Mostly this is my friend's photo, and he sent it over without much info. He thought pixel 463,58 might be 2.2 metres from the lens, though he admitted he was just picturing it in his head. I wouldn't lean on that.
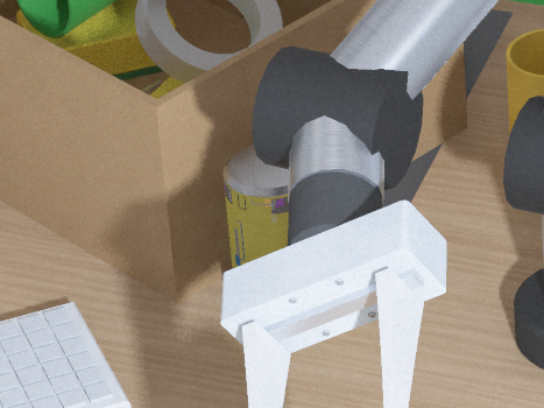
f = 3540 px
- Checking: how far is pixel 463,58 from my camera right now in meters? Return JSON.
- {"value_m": 2.67}
